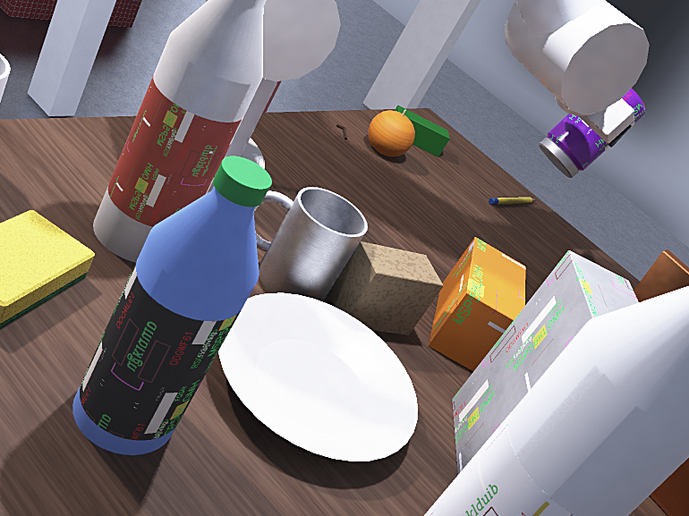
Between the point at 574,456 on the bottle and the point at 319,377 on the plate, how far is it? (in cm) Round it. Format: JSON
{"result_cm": 28}

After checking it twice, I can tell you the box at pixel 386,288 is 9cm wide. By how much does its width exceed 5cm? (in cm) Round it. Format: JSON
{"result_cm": 4}

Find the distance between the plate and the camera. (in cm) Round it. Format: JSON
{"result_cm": 64}

